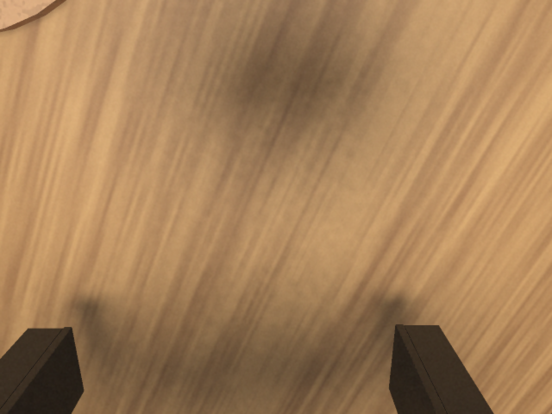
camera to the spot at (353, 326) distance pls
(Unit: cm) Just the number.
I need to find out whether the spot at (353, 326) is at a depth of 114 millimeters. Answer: 12.9
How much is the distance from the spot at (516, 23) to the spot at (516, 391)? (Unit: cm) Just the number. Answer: 11.2
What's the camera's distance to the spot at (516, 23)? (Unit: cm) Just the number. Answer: 10
